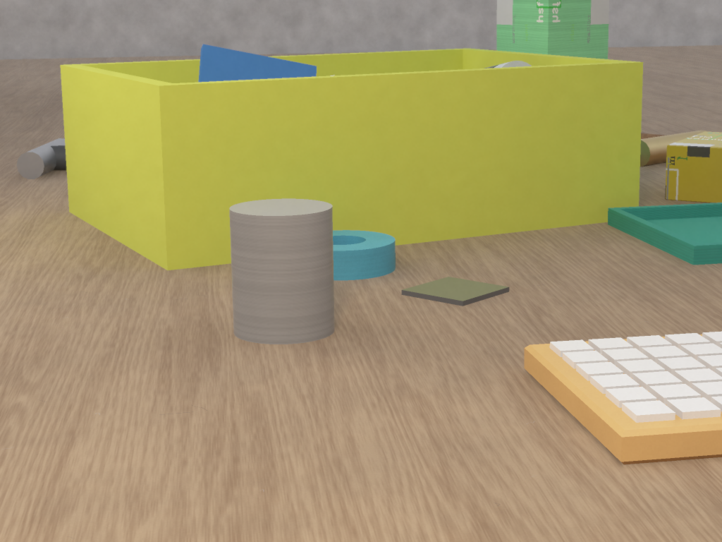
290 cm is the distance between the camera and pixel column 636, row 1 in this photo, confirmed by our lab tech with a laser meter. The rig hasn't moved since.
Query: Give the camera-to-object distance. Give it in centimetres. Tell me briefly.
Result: The camera is 290 centimetres from pixel column 636, row 1.
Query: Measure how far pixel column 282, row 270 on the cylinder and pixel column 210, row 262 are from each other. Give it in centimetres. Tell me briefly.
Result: 17.7 centimetres
